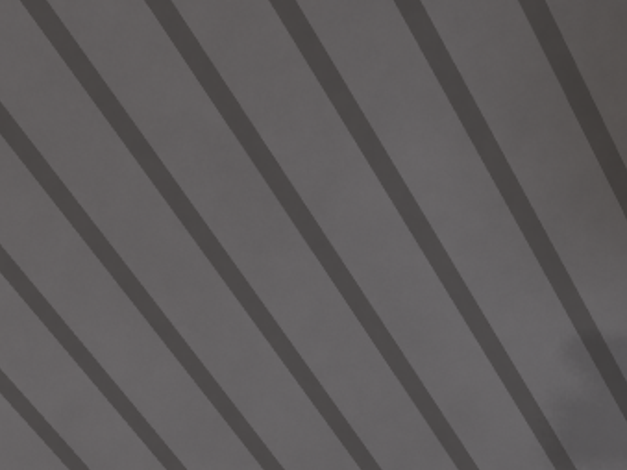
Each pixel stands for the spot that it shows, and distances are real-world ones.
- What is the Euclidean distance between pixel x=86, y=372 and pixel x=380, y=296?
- 0.09m.
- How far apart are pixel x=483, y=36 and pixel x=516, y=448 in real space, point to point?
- 0.12m.
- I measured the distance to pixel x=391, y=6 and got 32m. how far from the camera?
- About 0.23m, going by the photo. Is 32m a typo?
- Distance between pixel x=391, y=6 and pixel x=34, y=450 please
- 0.17m.
